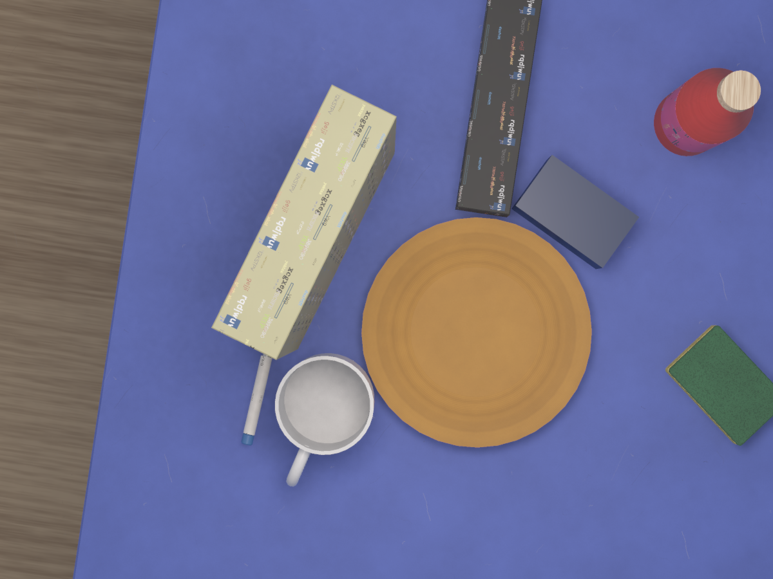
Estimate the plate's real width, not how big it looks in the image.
0.2 m
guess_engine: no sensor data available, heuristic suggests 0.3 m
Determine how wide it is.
0.2 m
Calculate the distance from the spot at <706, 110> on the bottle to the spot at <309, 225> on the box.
0.3 m
